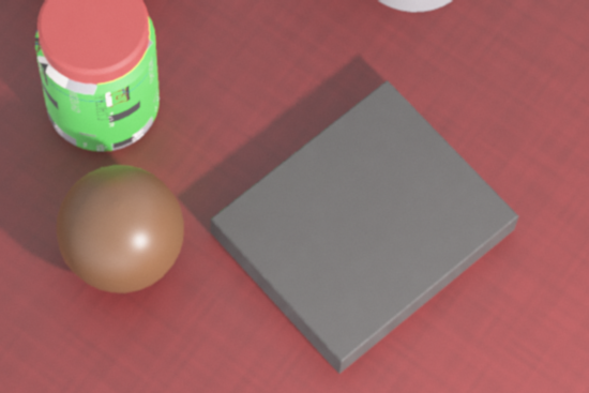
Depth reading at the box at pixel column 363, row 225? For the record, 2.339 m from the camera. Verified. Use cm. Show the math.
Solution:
Distance ~ 233.9 cm (your figure)
There's nothing to calculate: the depth is 233.9 cm.
